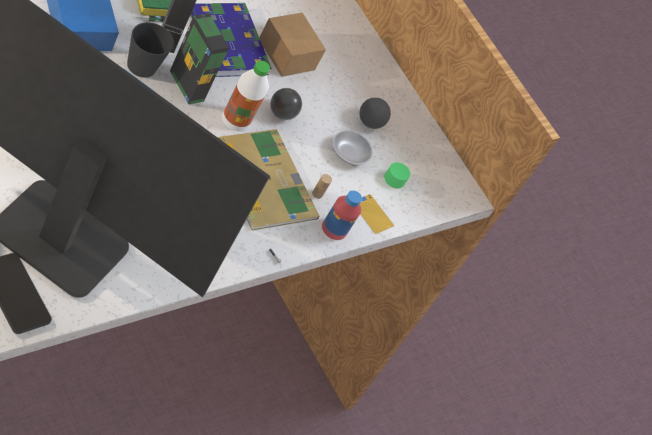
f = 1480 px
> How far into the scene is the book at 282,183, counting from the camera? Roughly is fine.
3 m
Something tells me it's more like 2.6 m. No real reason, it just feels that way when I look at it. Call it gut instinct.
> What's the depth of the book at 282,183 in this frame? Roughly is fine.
3 m
